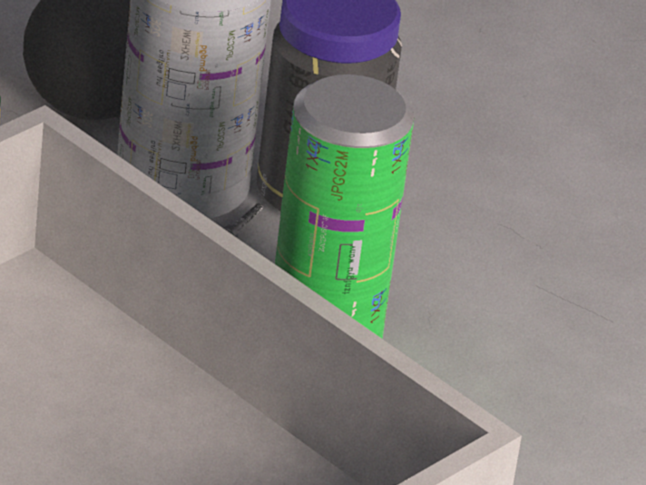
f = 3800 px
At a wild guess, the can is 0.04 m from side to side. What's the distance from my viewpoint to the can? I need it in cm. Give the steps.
Actual size ≈ 5.2 cm
Endpoints: (283, 194), (400, 211)
Size in the image = √((400 - 283)² + (211 - 194)²) = 118 px
Distance from the camera = focal length · actual size / size in the image = 3800 · 5.2 / 118 = 167.5 cm
